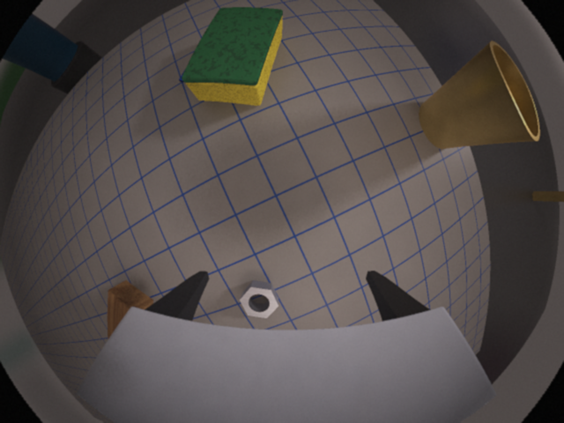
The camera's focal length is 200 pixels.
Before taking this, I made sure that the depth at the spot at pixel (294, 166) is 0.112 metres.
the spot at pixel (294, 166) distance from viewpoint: 0.112 metres.
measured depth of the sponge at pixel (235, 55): 0.08 metres.
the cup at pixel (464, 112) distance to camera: 0.066 metres.
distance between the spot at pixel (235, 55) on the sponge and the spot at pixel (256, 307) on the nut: 0.144 metres.
